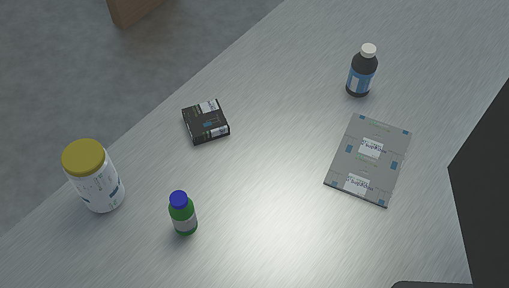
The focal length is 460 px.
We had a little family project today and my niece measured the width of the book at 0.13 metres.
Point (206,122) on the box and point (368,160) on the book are 0.348 metres apart.
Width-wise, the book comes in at 0.13 metres.
